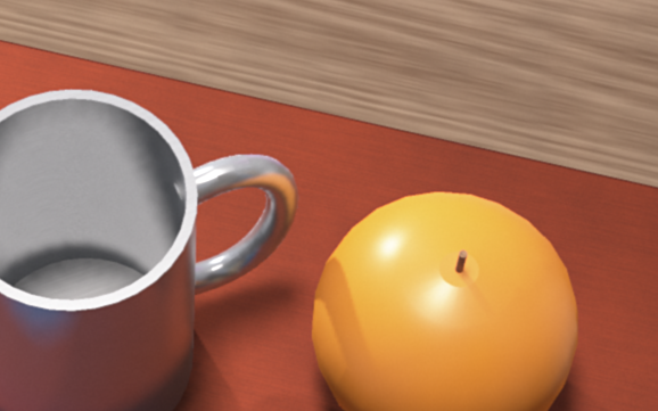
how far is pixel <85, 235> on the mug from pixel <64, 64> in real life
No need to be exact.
8 cm
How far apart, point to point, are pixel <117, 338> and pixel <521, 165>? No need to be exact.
19 cm
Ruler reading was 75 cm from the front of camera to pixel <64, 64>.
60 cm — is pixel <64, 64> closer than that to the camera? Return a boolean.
false
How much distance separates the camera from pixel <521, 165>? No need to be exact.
74 cm
